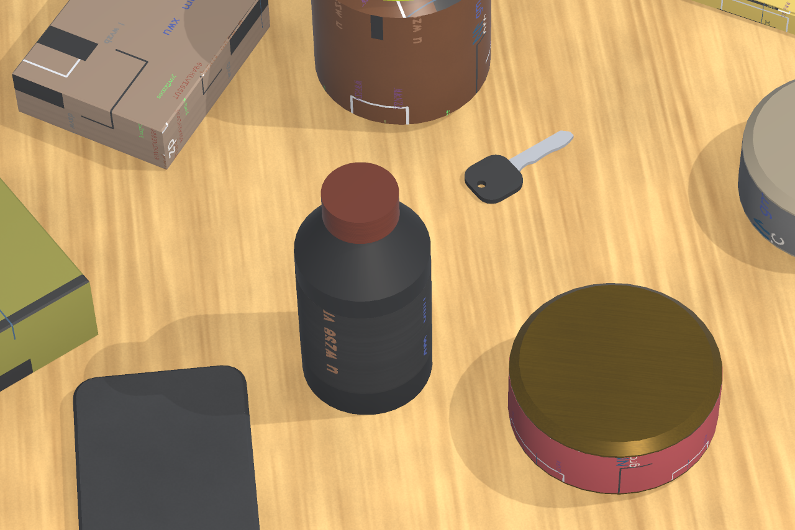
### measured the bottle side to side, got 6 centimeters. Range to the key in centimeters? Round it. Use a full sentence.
The distance from the camera to the key is 146 centimeters.

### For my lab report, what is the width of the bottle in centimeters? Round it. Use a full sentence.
The bottle has a width of 6 centimeters.

